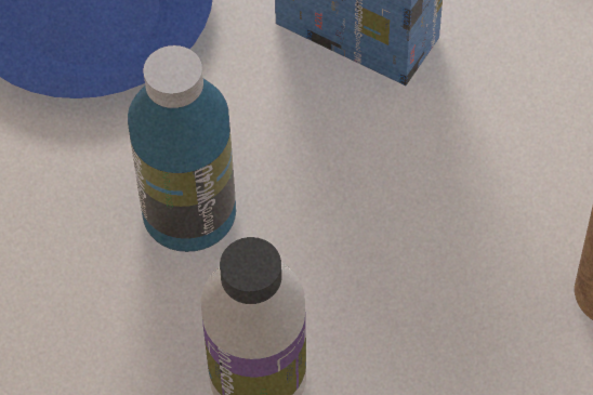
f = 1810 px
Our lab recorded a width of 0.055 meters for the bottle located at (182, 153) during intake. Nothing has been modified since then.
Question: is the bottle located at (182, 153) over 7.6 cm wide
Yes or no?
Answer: No.

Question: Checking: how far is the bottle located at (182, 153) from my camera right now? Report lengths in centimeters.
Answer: Approximately 99.6 cm.

